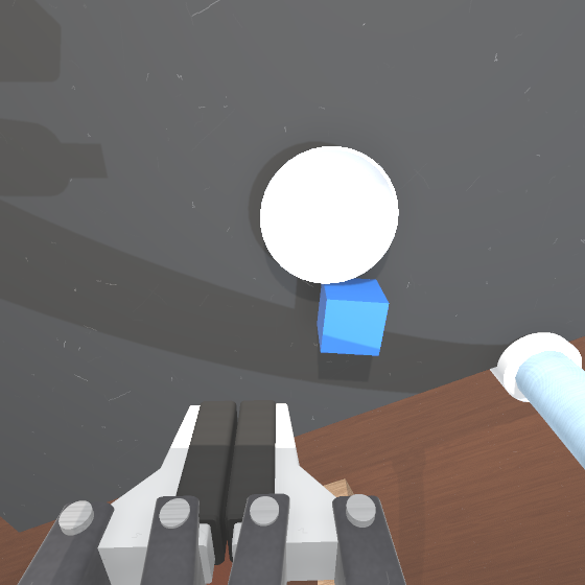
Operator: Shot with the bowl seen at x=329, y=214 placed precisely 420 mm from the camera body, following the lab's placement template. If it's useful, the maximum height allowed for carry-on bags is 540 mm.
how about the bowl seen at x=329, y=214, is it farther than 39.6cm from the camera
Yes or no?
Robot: Yes
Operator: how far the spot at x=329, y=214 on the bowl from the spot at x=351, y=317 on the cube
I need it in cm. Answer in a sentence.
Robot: In the real scene, the spot at x=329, y=214 on the bowl and the spot at x=351, y=317 on the cube are separated by 11.6cm, point to point.
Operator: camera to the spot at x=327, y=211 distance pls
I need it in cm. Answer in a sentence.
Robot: The camera sees the spot at x=327, y=211 at a depth of 41.9cm.
